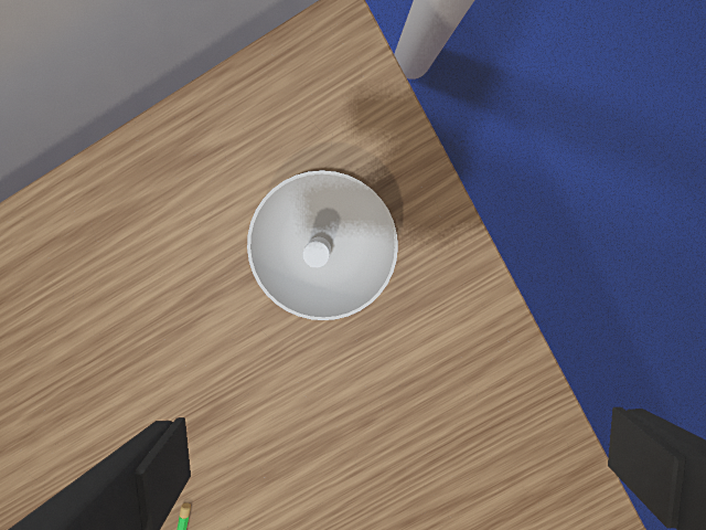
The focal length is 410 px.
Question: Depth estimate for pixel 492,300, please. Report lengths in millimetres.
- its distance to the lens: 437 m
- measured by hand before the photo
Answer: It looks closer to 437 mm, so I'd double-check that 437 m.

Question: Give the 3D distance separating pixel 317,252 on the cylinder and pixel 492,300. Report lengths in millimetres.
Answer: approx. 198 mm

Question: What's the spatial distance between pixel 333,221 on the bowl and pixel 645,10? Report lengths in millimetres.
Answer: approx. 1071 mm

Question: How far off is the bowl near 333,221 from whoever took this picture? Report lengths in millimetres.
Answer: approx. 415 mm

